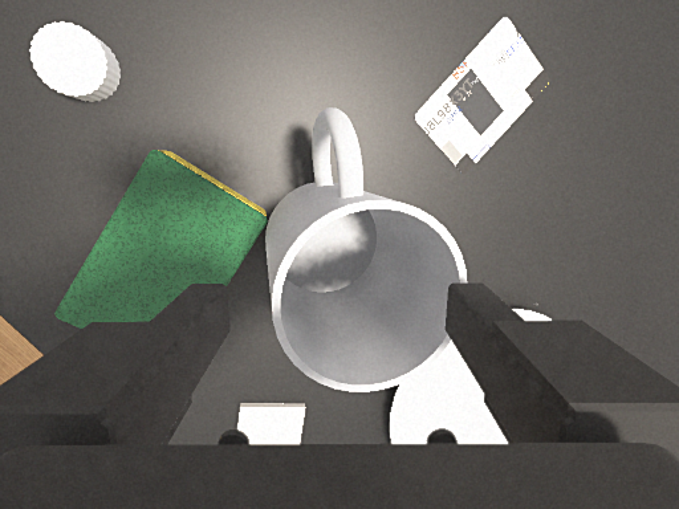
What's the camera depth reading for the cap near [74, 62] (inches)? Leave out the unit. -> 7.2
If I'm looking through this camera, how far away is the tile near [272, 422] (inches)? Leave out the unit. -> 10.6
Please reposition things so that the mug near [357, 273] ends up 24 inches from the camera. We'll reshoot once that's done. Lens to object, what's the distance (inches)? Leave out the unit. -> 10.1
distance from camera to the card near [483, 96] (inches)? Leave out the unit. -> 9.8
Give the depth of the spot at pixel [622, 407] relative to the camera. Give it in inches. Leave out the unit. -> 2.6
